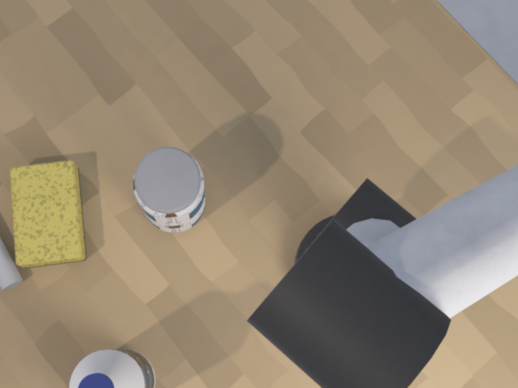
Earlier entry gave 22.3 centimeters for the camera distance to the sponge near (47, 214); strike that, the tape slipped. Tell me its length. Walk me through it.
Depth ≈ 88.6 cm
Edges: (42, 163), (51, 265)
Span in the image = √((51 - 42)² + (265 - 163)²) = 102 px
Focal length ≈ 790 px
Actual span = depth × span in the image / focal length = 88.6 × 102 / 790 = 11.4 cm
